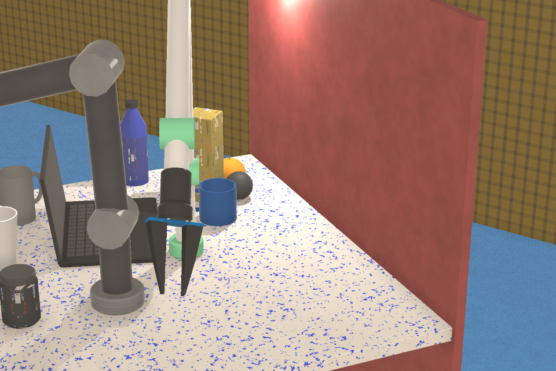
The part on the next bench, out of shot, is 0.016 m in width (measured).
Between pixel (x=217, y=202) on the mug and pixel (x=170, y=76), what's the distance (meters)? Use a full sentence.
A straight line from pixel (x=217, y=202) on the mug to pixel (x=170, y=76) would be 0.53 m long.
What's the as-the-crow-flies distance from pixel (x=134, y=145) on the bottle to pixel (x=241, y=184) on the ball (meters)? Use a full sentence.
In the real scene, pixel (x=134, y=145) on the bottle and pixel (x=241, y=184) on the ball are separated by 0.28 m, point to point.
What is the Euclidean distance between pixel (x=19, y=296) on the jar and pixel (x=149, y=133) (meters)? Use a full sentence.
As the crow flies, pixel (x=19, y=296) on the jar to pixel (x=149, y=133) is 3.52 m.
